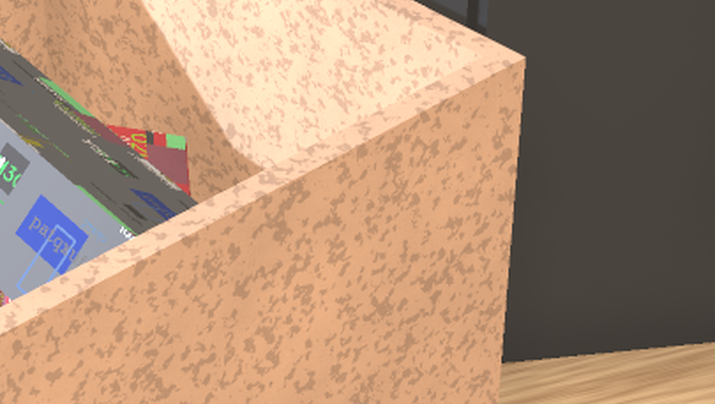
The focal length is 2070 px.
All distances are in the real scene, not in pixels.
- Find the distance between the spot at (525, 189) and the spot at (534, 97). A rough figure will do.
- 4 centimeters
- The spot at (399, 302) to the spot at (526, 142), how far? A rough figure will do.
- 16 centimeters
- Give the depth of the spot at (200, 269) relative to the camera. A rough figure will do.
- 60 centimeters
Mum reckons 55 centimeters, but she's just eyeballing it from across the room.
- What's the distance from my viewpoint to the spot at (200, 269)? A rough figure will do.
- 60 centimeters
